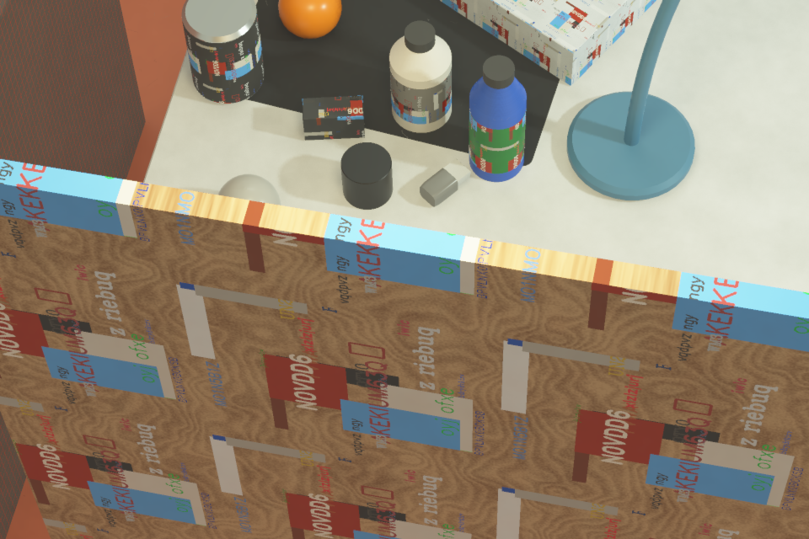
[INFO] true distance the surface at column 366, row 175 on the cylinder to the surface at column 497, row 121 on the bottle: 0.5ft.
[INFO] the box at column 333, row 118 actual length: 0.2ft.
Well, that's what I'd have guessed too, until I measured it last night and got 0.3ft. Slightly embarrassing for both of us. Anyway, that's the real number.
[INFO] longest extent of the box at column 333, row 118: 0.3ft.
